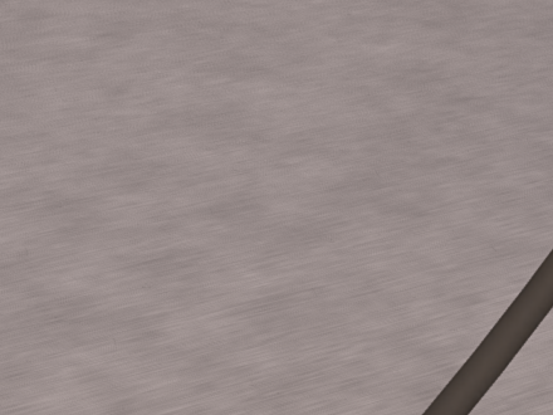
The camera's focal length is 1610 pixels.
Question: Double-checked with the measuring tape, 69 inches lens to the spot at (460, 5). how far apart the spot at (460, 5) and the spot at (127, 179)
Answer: 22.7 inches

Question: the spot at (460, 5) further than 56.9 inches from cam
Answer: yes

